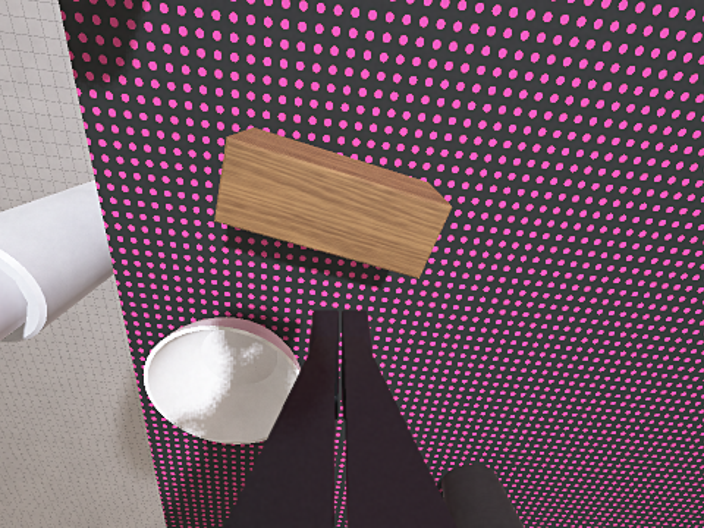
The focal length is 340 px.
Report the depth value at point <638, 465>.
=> It's 35.6cm away.
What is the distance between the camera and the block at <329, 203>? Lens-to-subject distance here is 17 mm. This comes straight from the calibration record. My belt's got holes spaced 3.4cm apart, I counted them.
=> It looks closer to 17cm, so I'd double-check that 17 mm.
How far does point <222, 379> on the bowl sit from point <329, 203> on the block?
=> ~20.3cm
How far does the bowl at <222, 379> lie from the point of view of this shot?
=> I'd estimate 28.9cm.
